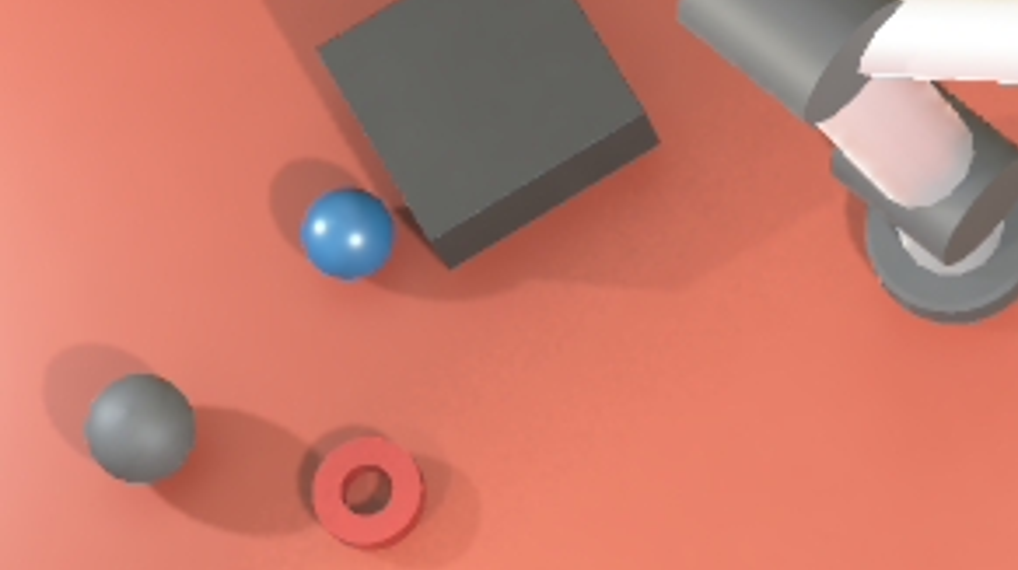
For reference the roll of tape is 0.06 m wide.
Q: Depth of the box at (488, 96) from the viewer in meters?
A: About 3.18 m.
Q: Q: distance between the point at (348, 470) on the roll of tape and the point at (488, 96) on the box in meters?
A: About 0.21 m.
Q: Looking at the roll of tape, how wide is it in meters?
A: 0.06 m.
